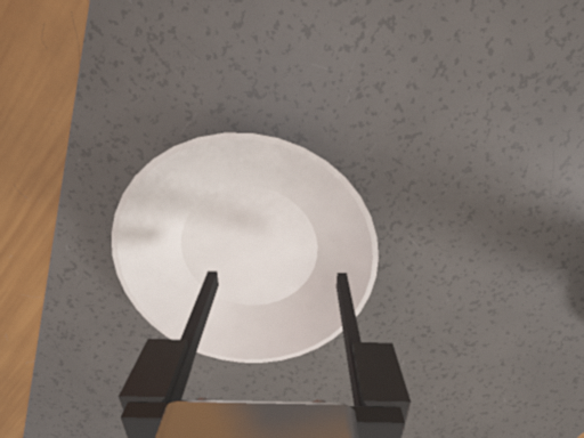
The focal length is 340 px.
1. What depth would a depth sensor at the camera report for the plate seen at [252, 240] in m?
0.205
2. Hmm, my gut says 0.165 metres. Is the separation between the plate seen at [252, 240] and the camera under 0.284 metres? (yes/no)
yes
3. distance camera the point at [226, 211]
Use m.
0.198
